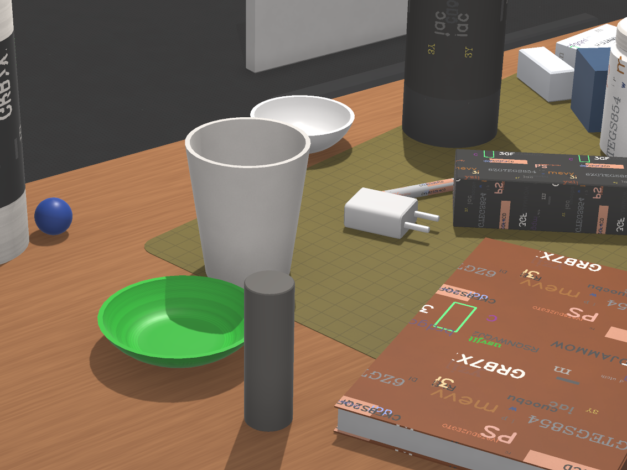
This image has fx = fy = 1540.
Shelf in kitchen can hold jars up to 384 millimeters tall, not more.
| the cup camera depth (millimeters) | 941 |
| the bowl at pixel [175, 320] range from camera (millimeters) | 939 |
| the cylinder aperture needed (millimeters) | 26 |
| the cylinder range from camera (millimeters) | 819 |
